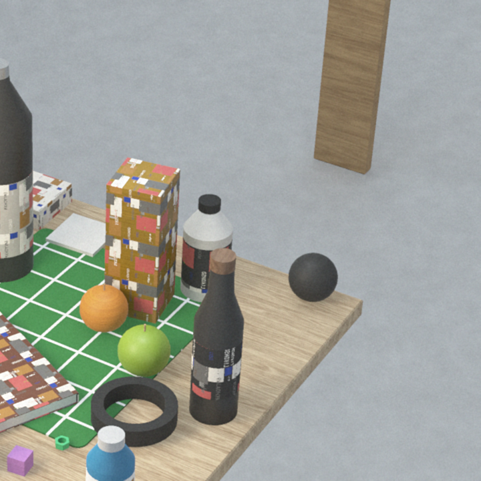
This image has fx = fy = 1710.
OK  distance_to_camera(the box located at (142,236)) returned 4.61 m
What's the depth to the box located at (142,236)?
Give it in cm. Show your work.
Distance = 461.0 cm (as stated)
So the depth is 461.0 cm.
